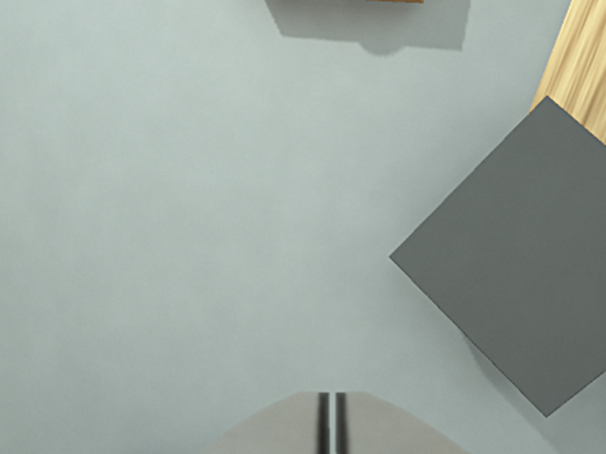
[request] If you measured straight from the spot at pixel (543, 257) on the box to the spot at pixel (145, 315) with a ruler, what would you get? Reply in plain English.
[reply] 331 mm
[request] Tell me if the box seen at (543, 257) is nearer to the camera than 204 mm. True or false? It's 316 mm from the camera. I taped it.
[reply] false
